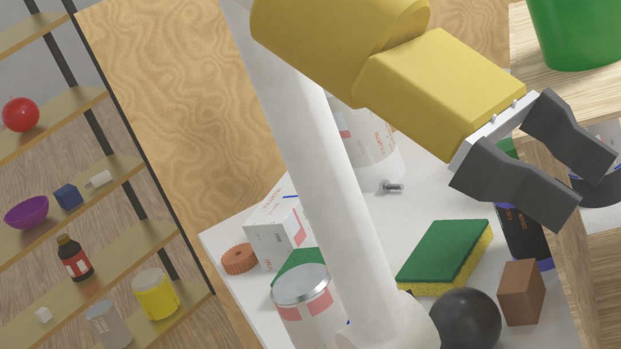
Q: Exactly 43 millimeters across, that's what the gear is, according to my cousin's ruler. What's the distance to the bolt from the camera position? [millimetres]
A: It's 1420 millimeters away.
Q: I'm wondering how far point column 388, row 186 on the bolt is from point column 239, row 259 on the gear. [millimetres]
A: 216 millimeters
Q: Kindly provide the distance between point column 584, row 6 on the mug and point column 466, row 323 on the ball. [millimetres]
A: It comes to 339 millimeters.
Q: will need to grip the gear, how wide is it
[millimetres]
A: According to the information above, 43 millimeters.
